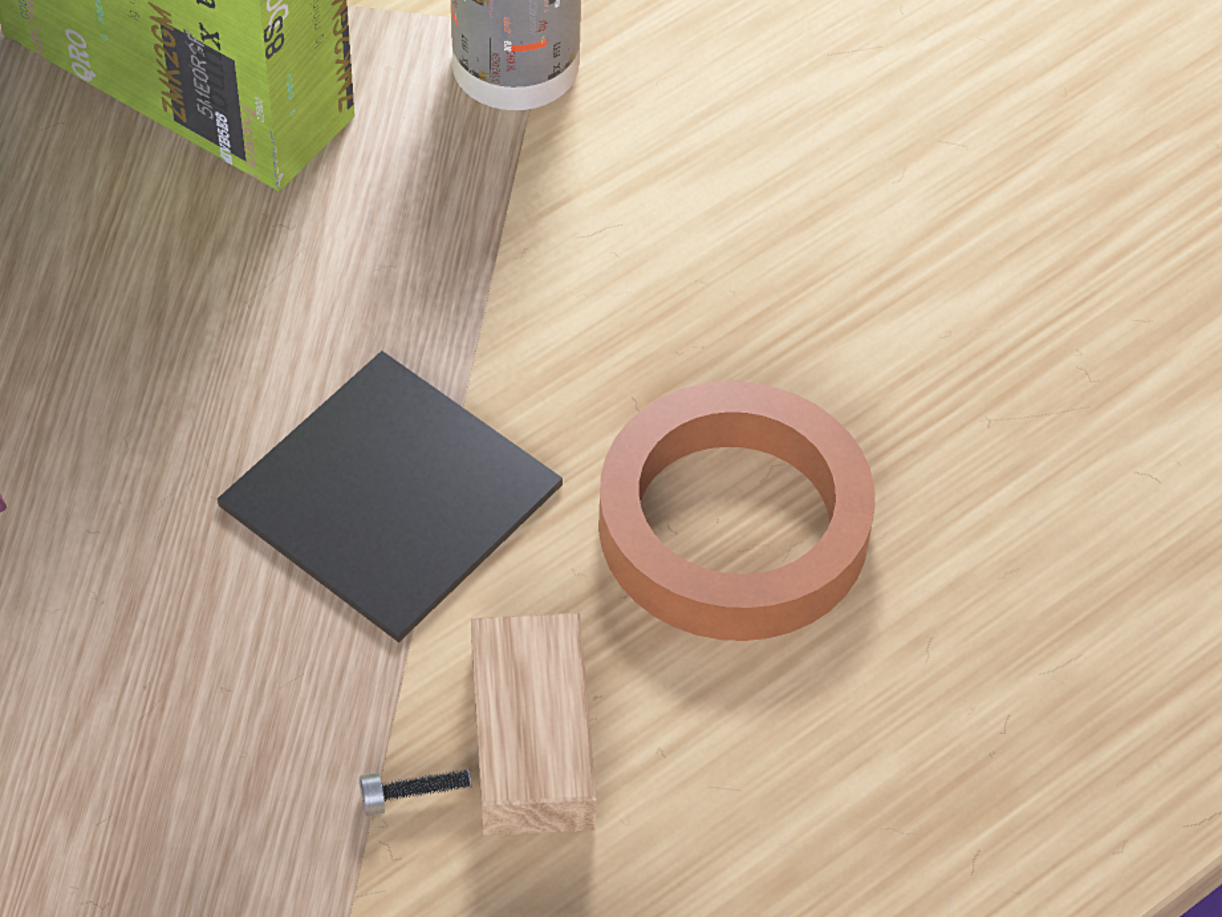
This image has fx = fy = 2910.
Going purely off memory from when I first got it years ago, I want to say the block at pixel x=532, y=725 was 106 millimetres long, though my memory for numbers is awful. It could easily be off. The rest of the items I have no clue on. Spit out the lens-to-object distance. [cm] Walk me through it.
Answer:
Physical size: about 8.3 cm
Edges: (527, 616), (540, 832)
Size in pixels = sqrt((540 - 527)^2 + (832 - 616)^2) = 216 px
Distance from the camera = focal length * physical size / size in pixels = 2910 * 8.3 / 216 = 111.8 cm
